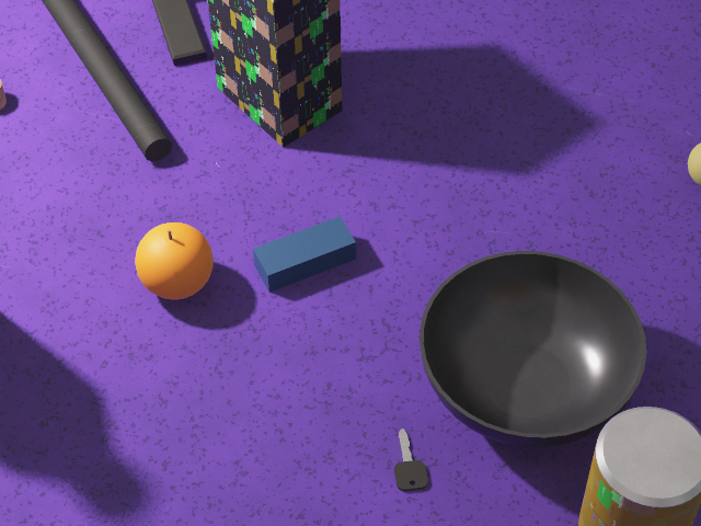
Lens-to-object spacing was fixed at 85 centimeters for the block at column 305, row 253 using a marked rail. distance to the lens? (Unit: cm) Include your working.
Distance from the camera = 85.0 cm, as given
No estimate is needed, so the answer is 85.0 cm.
